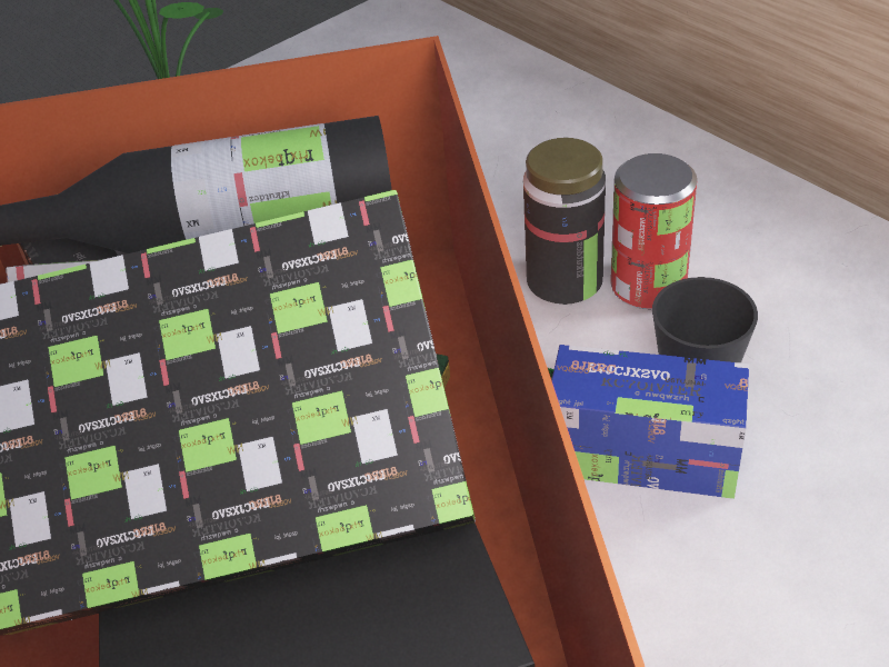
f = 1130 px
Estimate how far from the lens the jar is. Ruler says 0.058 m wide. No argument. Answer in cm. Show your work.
True size ≈ 5.8 cm (given)
Edges: (525, 221), (603, 221)
Size in the image = 603 - 525 = 78 px
Depth = focal length · true size / size in the image = 1130 · 5.8 / 78 = 84.0 cm
